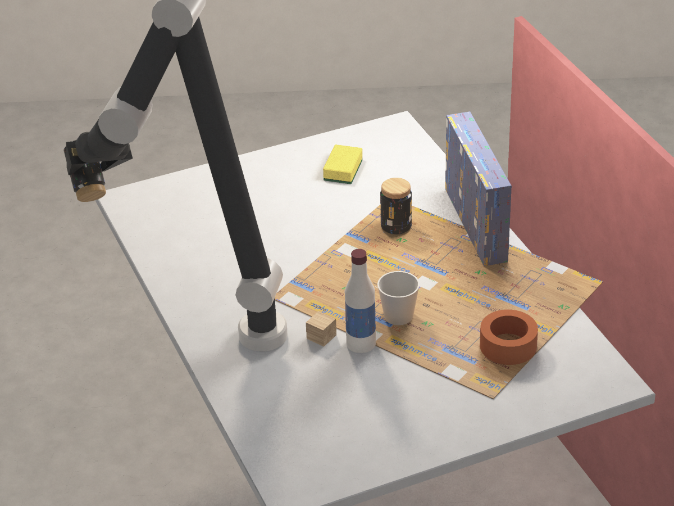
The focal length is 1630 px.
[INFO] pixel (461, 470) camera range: 4.33 metres.
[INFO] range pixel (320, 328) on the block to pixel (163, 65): 0.67 metres.
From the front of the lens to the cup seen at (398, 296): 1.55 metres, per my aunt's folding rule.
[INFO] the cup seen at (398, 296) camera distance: 1.55 metres.
